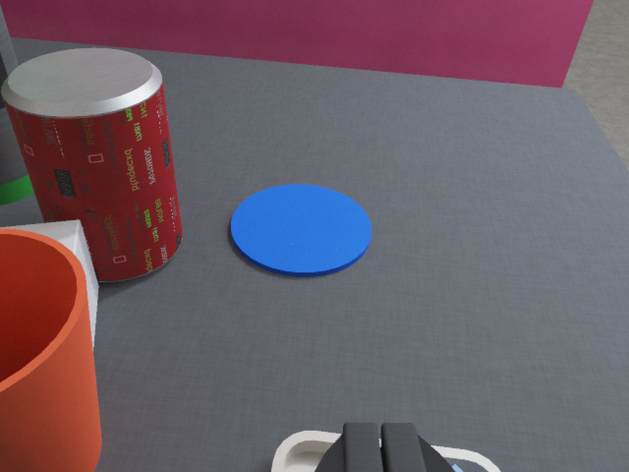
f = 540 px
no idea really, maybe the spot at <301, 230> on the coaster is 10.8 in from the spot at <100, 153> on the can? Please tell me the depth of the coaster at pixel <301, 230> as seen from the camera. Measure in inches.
13.7 in

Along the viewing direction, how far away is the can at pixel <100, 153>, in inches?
10 in

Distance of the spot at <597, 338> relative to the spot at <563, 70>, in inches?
16.4 in

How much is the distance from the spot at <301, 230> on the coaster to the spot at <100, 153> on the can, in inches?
5.4 in

